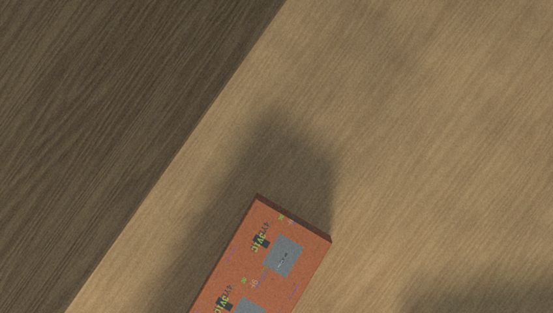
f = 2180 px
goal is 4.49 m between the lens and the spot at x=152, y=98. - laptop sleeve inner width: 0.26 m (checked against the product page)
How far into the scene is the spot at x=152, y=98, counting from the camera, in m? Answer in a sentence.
The spot at x=152, y=98 sits about 2.59 m away.
